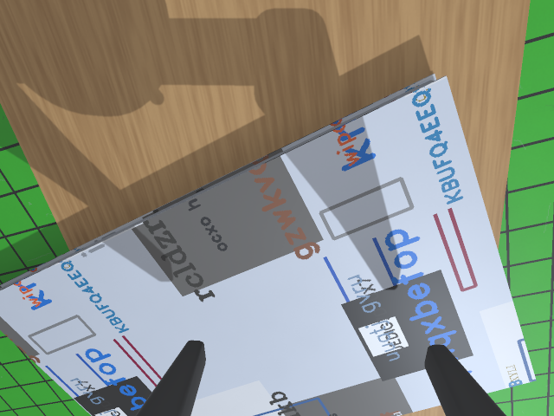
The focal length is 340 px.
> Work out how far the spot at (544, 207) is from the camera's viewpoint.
about 151 millimeters
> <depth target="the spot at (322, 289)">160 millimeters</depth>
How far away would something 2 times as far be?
320 millimeters
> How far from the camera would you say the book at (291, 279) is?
about 159 millimeters
